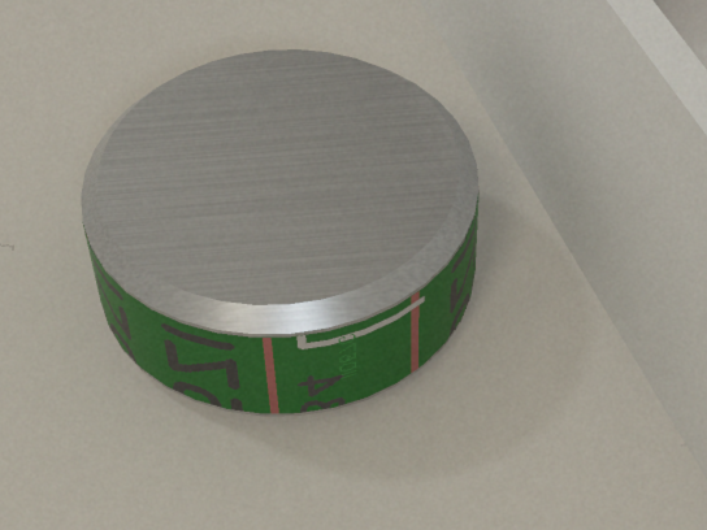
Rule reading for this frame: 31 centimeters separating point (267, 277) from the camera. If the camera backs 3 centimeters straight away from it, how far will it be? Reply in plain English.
That comes to 34 centimeters.
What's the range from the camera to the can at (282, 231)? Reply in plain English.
The camera is separated from the can at (282, 231) by 31.8 centimeters.
